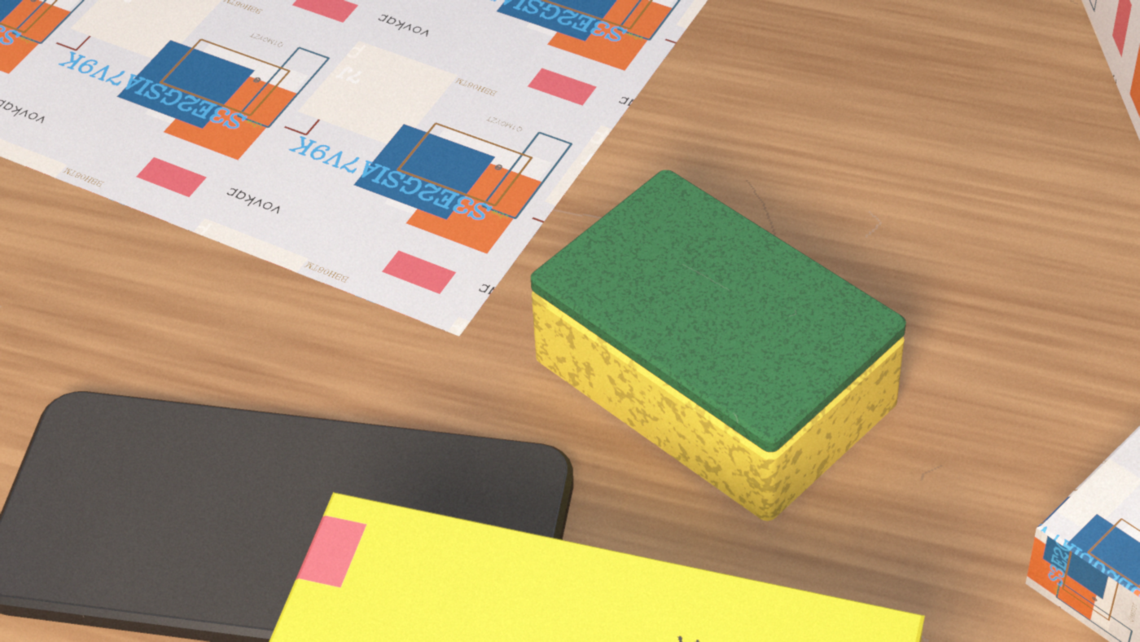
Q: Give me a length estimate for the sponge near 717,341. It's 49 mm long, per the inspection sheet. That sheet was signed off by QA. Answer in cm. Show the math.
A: Physical size = 4.9 cm (given)
No estimate is needed, so the answer is 4.9 cm.
